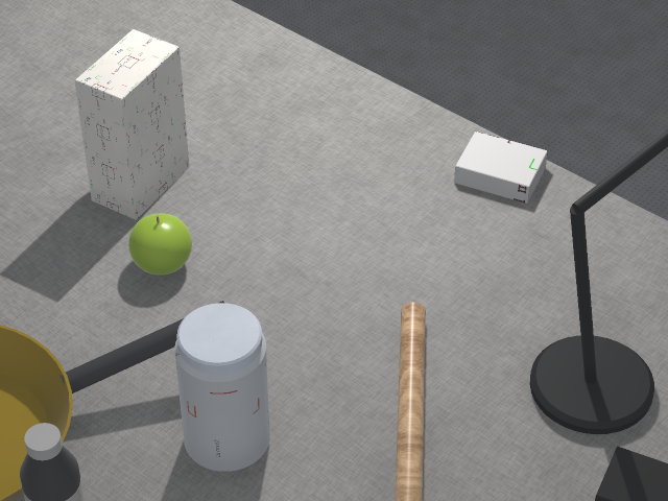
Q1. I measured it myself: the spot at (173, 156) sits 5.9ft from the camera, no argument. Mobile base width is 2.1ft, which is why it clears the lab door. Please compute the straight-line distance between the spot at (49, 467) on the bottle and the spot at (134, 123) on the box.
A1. ~1.5ft

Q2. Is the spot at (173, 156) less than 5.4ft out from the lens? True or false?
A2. false

